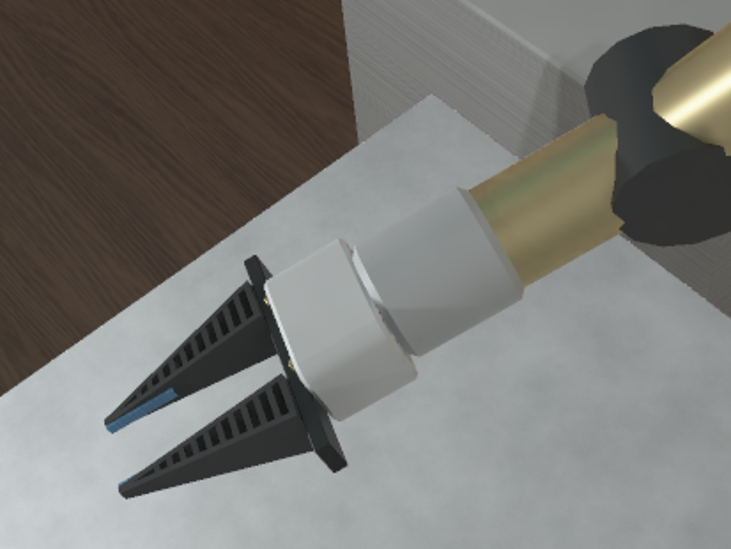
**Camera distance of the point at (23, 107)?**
Roughly 231 cm

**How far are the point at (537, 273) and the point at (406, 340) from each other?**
Roughly 5 cm

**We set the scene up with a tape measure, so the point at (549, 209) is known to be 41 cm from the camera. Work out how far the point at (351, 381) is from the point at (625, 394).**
Roughly 49 cm

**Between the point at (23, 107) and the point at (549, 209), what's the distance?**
Roughly 205 cm

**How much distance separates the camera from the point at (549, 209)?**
41 cm

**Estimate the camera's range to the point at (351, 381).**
Roughly 42 cm

